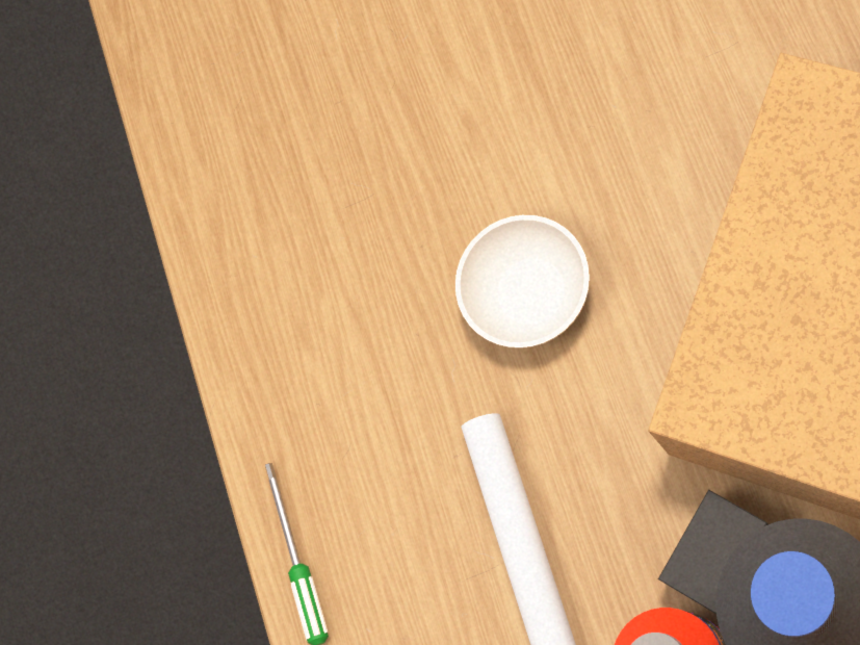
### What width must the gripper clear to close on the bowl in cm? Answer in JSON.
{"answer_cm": 8.1}

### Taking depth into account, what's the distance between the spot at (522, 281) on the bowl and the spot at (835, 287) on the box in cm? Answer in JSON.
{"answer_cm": 21.4}

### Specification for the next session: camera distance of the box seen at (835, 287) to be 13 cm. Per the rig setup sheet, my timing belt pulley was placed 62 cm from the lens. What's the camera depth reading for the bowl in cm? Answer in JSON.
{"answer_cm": 86.8}

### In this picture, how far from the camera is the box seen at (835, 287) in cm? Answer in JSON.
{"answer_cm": 74.1}

